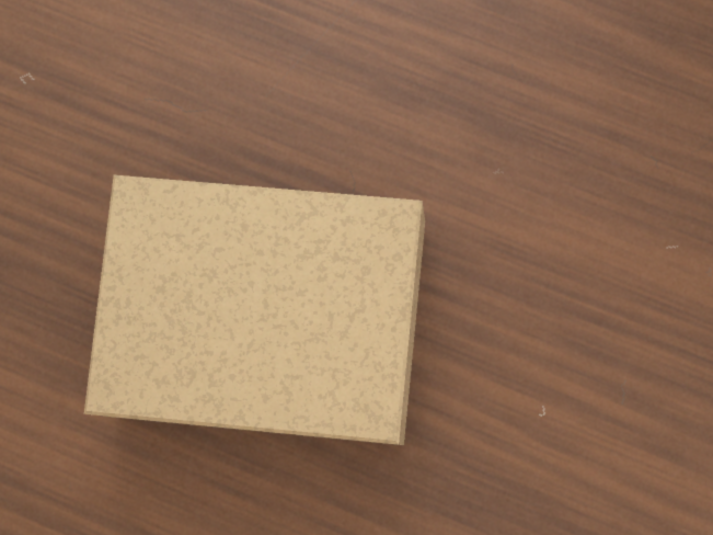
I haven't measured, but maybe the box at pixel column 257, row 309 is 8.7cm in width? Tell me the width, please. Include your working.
Distance from the camera ≈ 27.2 cm
Edge pixels: (99, 292), (414, 323)
Apparent size = √((414 - 99)² + (323 - 292)²) = 317 px
Focal length ≈ 1130 px
Real size = distance from the camera · apparent size / focal length = 27.2 · 317 / 1130 = 7.6 cm
